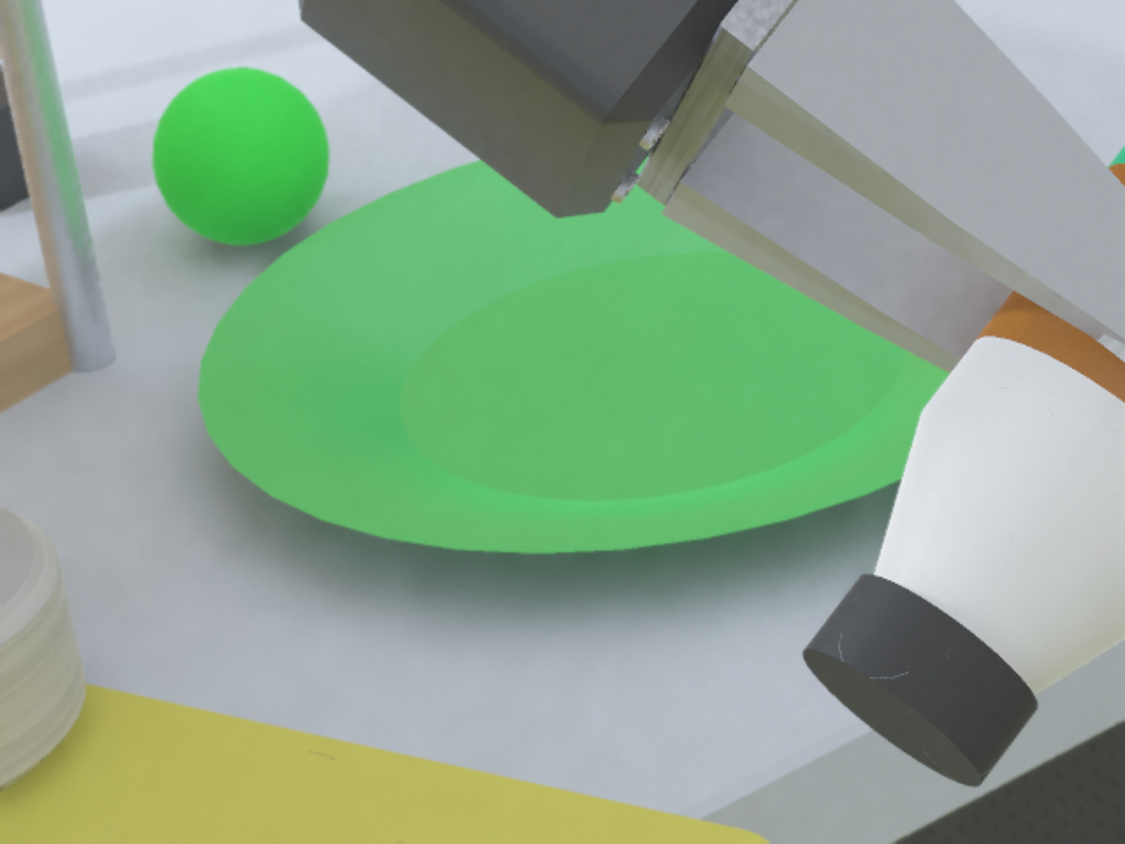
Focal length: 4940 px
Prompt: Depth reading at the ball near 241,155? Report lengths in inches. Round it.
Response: 43

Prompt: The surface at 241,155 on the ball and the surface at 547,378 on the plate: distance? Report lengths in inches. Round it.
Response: 4

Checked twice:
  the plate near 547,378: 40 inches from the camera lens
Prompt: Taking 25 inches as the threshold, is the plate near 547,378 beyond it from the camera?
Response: yep

